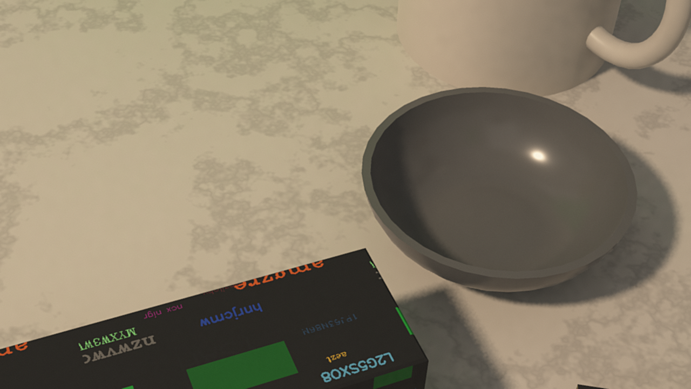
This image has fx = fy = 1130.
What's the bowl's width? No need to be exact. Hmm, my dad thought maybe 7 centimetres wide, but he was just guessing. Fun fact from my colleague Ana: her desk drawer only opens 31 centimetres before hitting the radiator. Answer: It measures about 9 centimetres.
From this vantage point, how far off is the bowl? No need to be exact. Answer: 41 centimetres or so.
